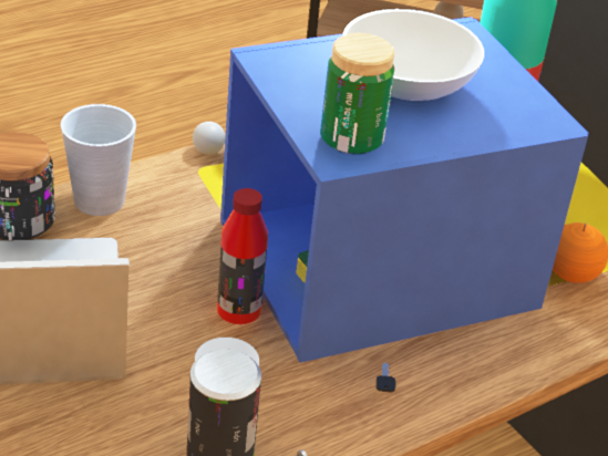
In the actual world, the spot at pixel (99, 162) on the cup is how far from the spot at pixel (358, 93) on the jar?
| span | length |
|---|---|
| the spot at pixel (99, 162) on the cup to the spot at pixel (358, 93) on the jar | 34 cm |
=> 34 cm
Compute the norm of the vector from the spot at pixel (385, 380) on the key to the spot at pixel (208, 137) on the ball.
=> About 38 cm
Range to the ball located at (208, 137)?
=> About 141 cm
